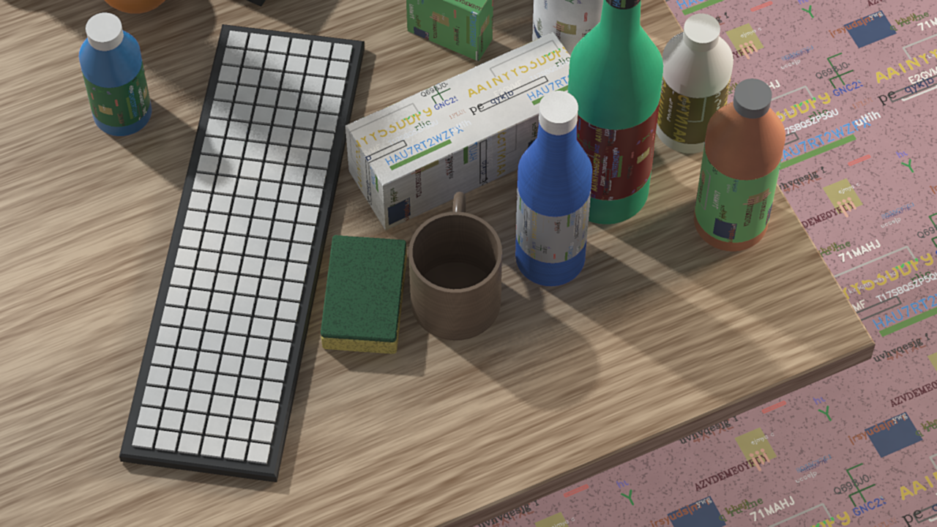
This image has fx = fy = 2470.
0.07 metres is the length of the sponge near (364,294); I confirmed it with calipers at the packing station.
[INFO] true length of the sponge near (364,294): 0.07 metres
